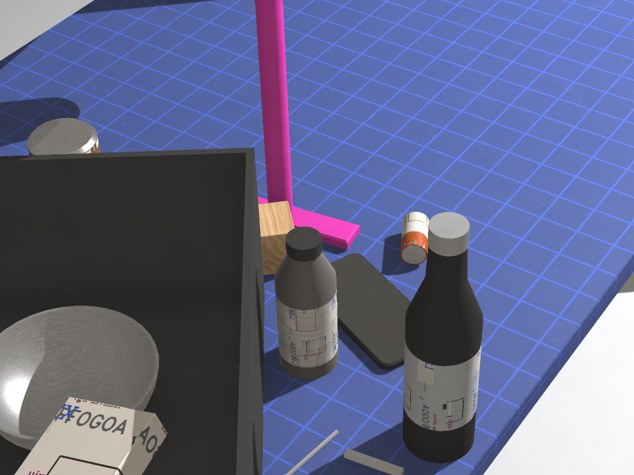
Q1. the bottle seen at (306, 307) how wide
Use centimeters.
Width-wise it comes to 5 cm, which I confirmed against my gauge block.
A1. 5 cm.

